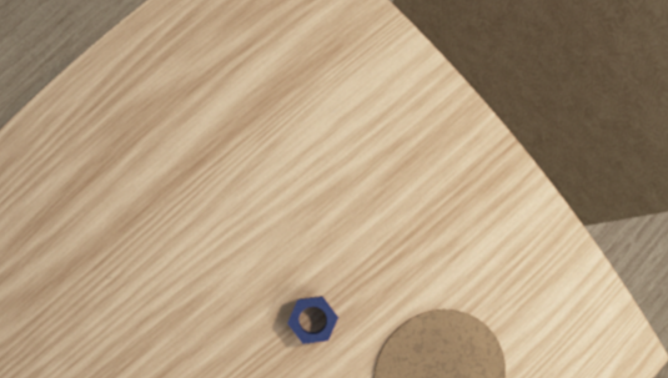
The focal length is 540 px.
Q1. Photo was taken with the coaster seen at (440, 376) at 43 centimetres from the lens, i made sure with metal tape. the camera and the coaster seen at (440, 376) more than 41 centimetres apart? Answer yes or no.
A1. Yes.

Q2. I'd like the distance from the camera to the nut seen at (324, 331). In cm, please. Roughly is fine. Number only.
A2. 42

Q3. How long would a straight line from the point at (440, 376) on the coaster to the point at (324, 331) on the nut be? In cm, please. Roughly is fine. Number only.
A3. 11

